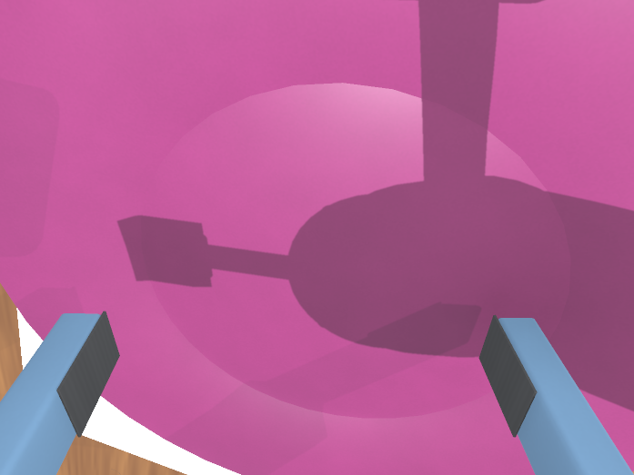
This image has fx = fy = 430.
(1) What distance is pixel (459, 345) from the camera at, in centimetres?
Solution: 14.6 cm
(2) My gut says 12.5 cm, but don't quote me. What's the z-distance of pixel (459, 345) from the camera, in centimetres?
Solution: 14.6 cm
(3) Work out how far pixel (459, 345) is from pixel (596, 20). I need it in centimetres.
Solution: 10.3 cm
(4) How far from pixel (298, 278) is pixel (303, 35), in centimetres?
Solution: 7.6 cm
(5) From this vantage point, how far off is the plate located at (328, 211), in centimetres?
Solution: 12.5 cm
